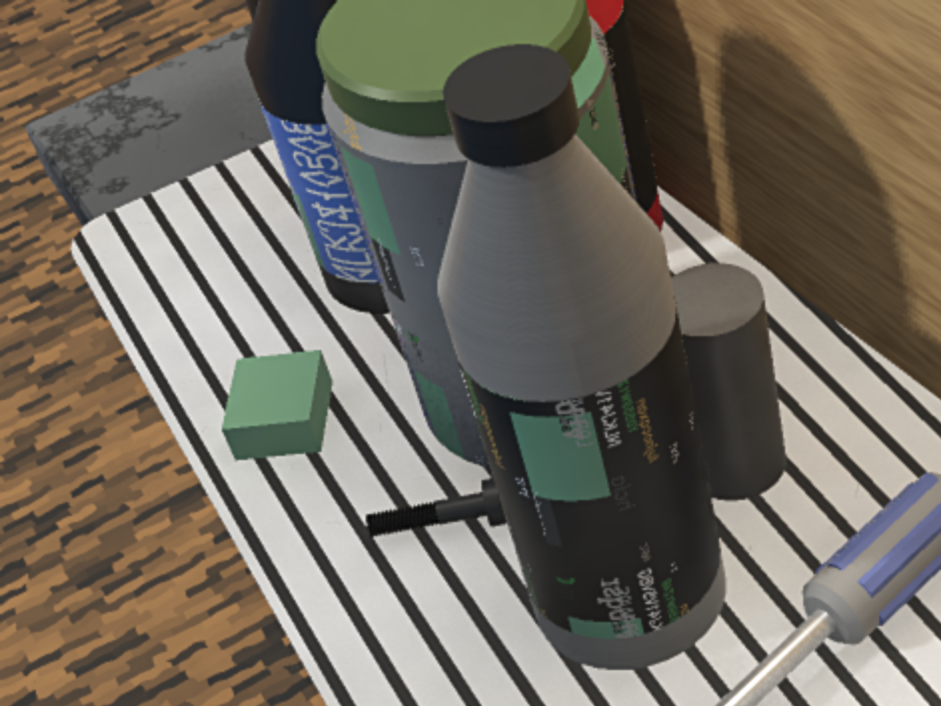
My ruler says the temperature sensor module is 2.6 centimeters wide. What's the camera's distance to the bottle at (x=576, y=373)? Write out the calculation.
True size ≈ 5.7 cm
Edges: (465, 388), (678, 325)
Apparent size = √((678 − 465)² + (388 − 325)²) = 222 px
Focal length ≈ 1890 px
Distance from the camera = focal length × true size / apparent size = 1890 × 5.7 / 222 = 48.5 cm
